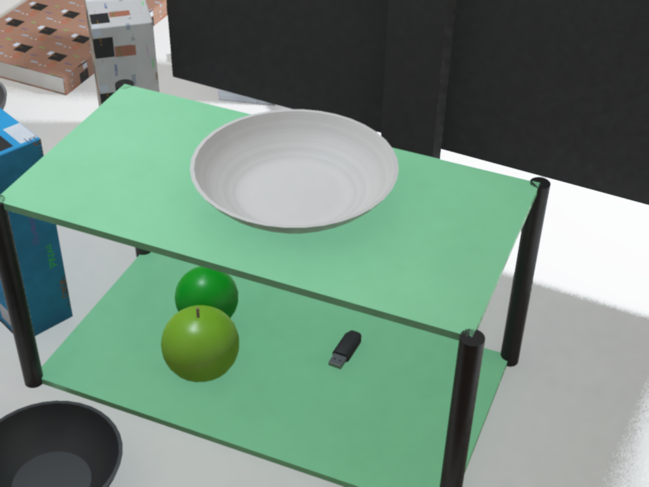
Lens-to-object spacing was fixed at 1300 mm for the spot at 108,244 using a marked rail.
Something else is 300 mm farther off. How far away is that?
It works out to 1600 mm.
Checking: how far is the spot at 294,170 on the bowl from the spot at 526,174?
524 mm
